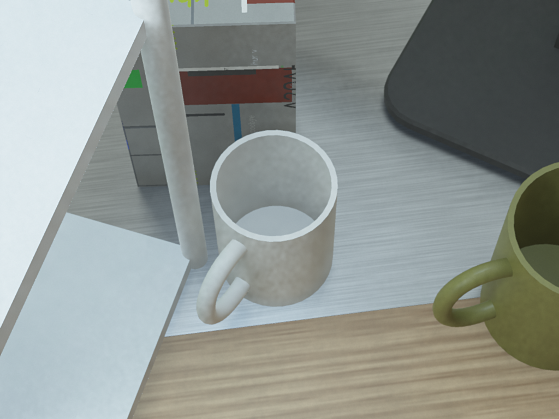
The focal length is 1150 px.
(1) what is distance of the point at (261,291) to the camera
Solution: 625mm.
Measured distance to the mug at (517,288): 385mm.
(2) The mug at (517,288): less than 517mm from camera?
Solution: Yep.
